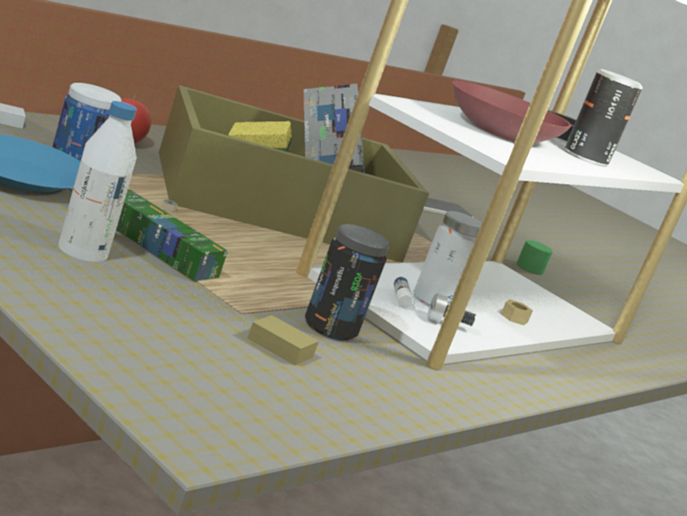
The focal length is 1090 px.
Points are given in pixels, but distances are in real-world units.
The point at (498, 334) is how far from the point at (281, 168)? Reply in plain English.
Going straight from the point at (281, 168) to the point at (498, 334) covers 0.4 m.
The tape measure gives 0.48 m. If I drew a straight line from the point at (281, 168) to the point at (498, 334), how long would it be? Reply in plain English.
A string stretched from the point at (281, 168) to the point at (498, 334) would measure 0.48 m.
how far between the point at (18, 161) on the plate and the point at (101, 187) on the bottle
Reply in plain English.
From the point at (18, 161) on the plate to the point at (101, 187) on the bottle it is 0.38 m.
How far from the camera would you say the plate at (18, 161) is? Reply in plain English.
The plate at (18, 161) is at a depth of 1.84 m.
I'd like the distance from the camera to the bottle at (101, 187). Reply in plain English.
The depth of the bottle at (101, 187) is 1.53 m.
